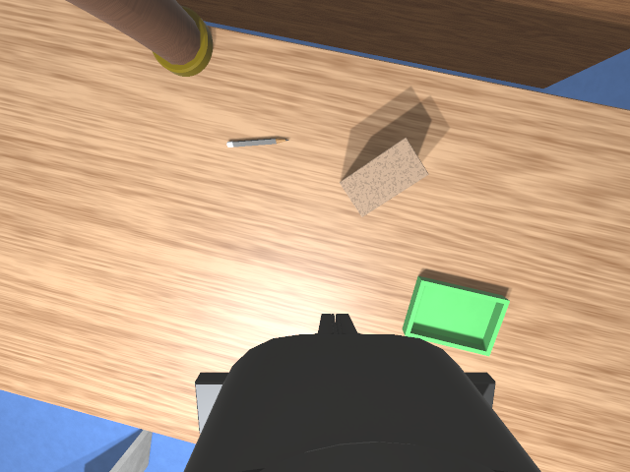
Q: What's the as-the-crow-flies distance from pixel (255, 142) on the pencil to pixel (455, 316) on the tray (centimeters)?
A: Approximately 42.7 centimeters.
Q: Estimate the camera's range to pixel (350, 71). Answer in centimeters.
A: Approximately 42.9 centimeters.
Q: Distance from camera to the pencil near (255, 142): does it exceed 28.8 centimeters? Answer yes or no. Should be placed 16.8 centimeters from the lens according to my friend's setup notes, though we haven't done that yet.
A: Yes.
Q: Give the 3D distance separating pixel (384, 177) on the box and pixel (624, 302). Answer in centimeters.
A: Approximately 44.3 centimeters.
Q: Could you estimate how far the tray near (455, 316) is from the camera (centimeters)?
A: Approximately 47.7 centimeters.
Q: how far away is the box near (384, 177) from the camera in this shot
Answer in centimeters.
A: Approximately 35.6 centimeters.
